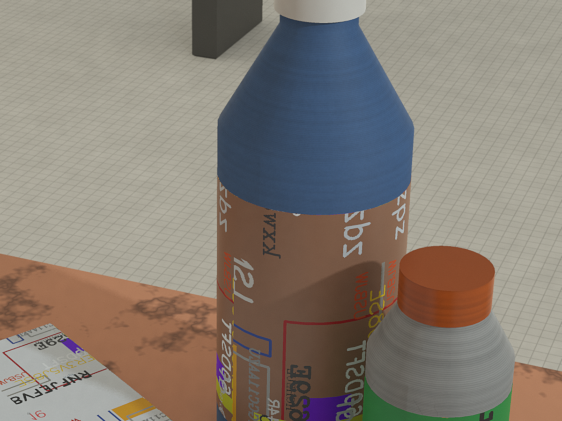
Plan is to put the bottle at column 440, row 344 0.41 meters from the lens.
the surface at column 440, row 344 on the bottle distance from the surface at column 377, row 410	0.033 meters
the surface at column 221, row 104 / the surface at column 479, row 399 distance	2.328 meters
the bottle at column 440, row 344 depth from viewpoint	0.47 meters
